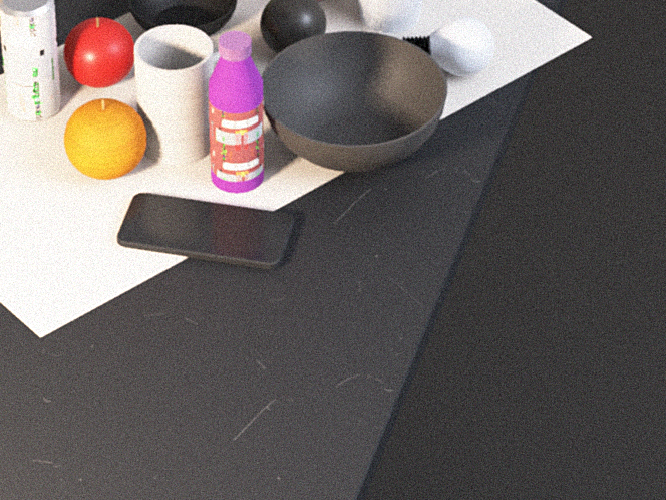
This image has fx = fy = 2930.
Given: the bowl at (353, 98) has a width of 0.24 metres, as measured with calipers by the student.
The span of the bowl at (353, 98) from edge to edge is 0.24 metres.
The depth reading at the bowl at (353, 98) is 3.94 metres.
